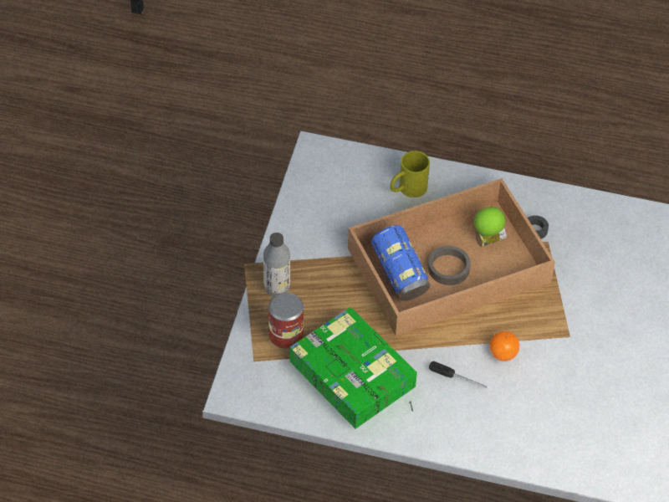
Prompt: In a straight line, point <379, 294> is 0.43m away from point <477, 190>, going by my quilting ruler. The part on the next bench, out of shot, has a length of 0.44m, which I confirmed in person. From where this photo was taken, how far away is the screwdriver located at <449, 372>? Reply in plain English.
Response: 4.54m from the camera.

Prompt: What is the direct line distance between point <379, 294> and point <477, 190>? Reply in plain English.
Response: From what you told me, 0.43m.

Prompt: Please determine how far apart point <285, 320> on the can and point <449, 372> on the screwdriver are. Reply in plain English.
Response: Straight line: 0.44m.

